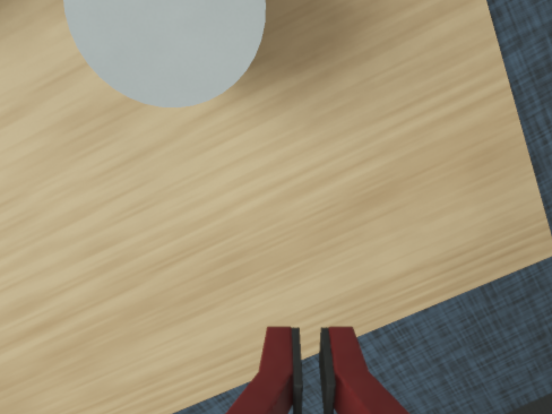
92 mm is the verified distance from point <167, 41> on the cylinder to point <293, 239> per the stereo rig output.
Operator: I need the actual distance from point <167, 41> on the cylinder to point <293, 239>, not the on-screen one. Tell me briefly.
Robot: It comes to 92 mm.
